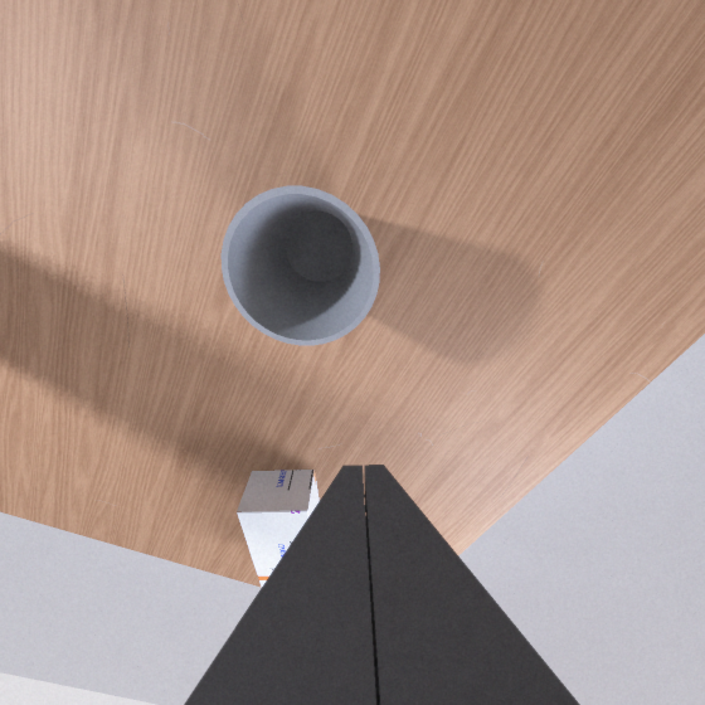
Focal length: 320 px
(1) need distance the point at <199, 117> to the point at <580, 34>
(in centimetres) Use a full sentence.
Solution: The Euclidean distance from the point at <199, 117> to the point at <580, 34> measures 20.8 centimeters.
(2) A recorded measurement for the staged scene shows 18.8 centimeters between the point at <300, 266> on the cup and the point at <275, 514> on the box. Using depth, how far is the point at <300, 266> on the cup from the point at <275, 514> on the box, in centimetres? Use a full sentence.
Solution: The distance from the point at <300, 266> on the cup to the point at <275, 514> on the box is 18.8 centimeters.
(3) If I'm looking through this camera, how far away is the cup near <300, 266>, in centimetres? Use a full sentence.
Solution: The distance from the camera to the cup near <300, 266> is 20.2 centimeters.
